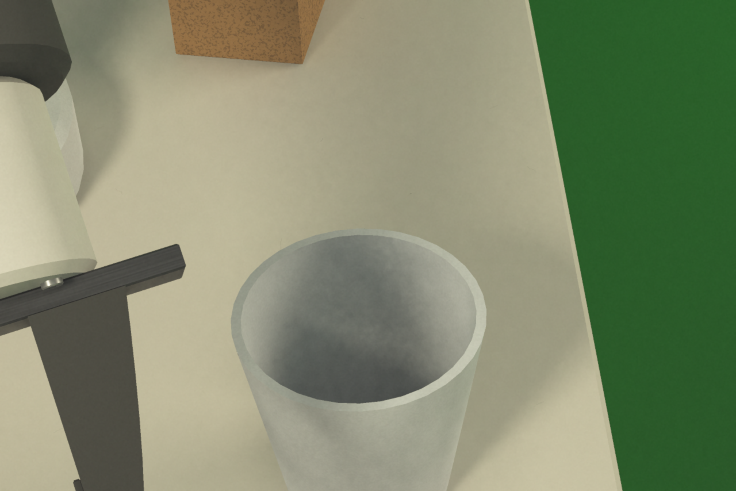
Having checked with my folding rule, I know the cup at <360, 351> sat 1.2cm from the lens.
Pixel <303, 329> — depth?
I'd say 52.8cm.
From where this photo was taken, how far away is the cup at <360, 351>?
About 54.1cm, going by the photo. Is 1.2cm a typo?
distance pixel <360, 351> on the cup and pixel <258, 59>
Estimated: 20.9cm.
